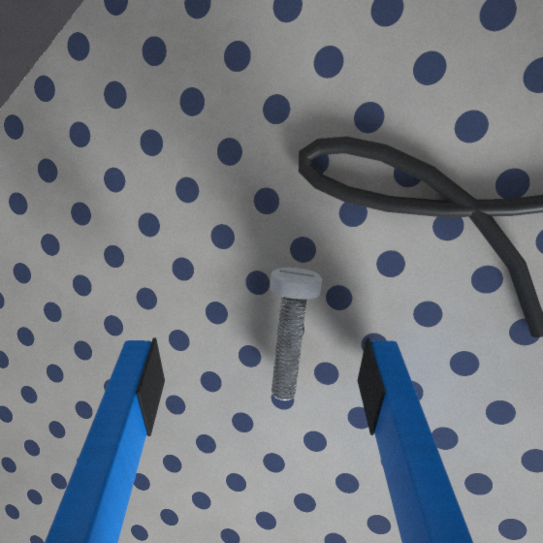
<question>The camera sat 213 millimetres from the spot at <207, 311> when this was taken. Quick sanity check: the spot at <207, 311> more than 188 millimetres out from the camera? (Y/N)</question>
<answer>Y</answer>
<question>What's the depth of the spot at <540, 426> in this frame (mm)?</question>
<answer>184</answer>
